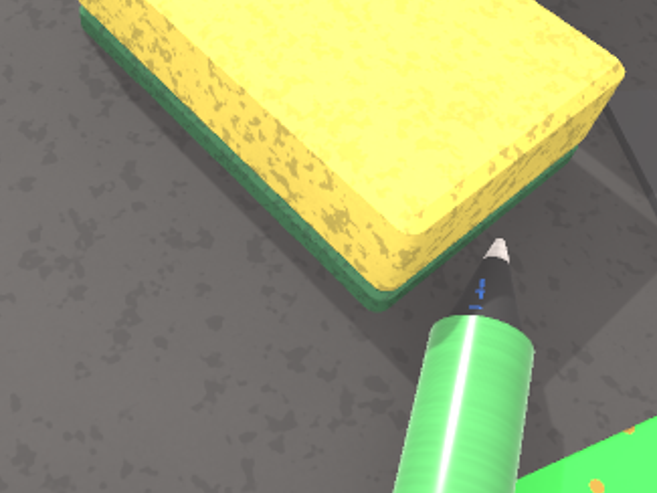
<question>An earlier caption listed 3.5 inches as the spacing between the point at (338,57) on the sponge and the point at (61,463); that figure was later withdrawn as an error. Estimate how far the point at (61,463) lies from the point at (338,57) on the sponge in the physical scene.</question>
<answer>3 inches</answer>
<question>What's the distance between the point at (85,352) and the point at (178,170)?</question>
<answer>1.5 inches</answer>
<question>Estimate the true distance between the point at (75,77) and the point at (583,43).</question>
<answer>3.7 inches</answer>
